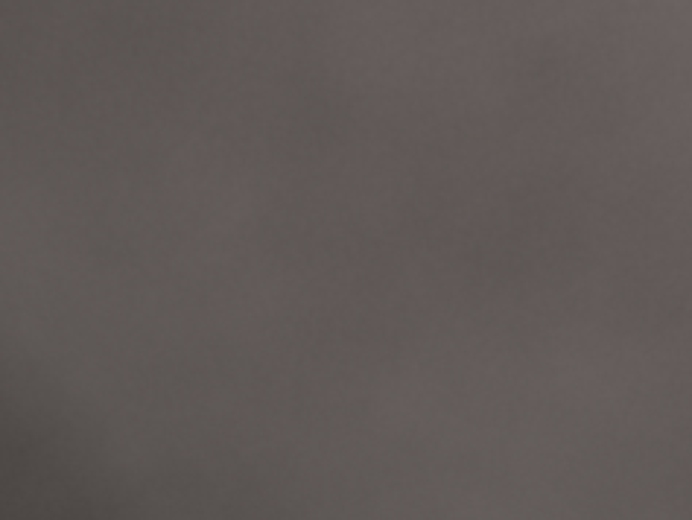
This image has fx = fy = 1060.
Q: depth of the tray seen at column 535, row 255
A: approx. 5.2 in
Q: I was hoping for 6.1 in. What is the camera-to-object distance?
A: approx. 5.2 in
